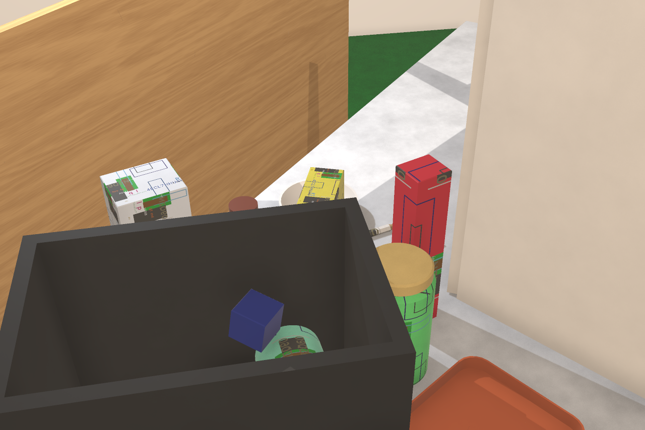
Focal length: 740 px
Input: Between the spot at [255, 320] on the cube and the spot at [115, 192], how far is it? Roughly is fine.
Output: 19 cm
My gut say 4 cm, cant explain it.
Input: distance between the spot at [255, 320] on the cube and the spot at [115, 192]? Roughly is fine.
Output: 19 cm
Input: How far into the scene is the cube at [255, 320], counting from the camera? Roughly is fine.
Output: 66 cm
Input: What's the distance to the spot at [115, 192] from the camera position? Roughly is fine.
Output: 71 cm
